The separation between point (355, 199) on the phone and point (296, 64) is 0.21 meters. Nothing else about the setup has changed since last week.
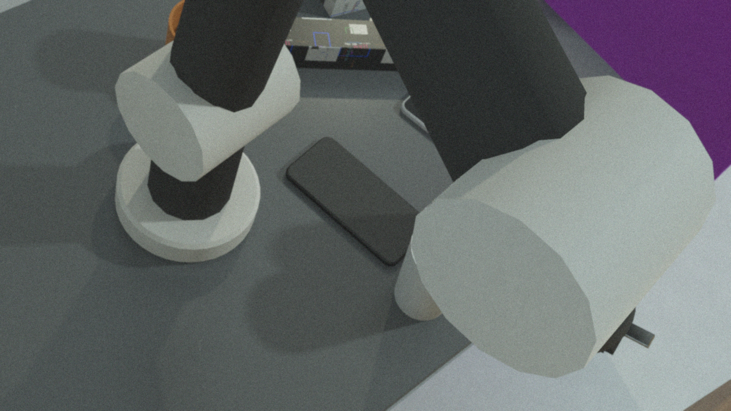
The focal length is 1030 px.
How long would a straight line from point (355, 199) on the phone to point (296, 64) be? 0.21 meters
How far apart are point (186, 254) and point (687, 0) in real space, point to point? approximately 0.986 meters
